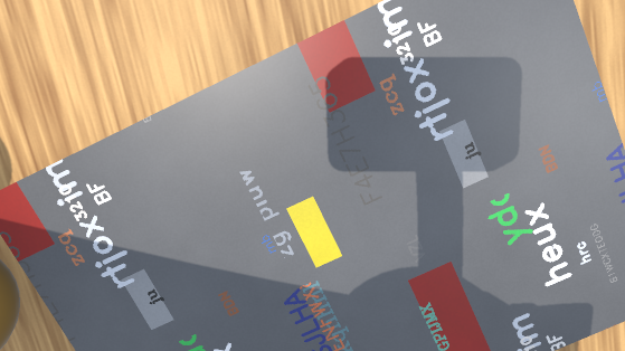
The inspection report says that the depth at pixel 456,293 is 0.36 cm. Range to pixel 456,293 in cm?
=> About 18.4 cm, going by the photo. Is 0.36 cm a typo?
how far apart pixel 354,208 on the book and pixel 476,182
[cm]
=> About 4.3 cm, straight-line.
